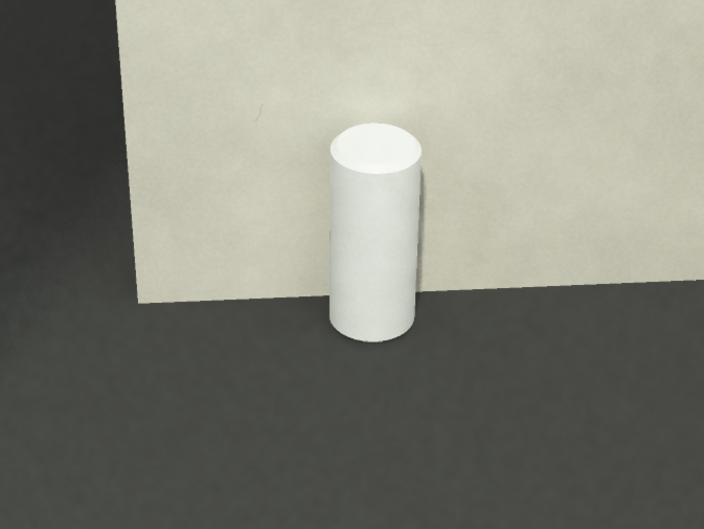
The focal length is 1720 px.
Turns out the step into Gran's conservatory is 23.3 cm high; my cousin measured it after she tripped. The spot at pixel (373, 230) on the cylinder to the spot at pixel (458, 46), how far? 4 cm
